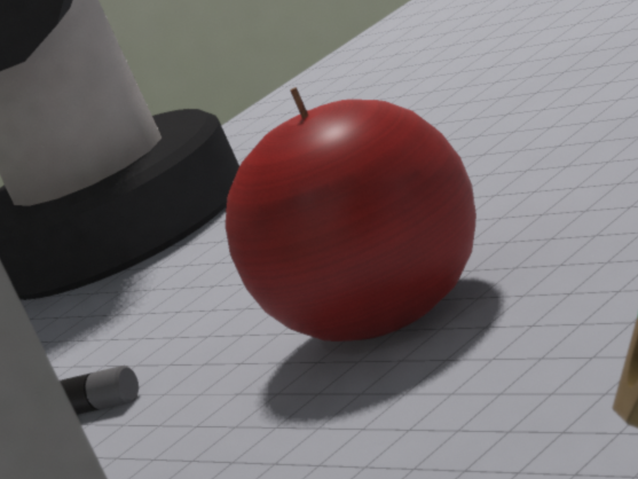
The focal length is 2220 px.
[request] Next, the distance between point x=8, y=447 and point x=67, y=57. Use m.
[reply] 0.65 m
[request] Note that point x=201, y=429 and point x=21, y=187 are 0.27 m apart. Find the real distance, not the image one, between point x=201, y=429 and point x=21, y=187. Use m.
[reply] 0.27 m
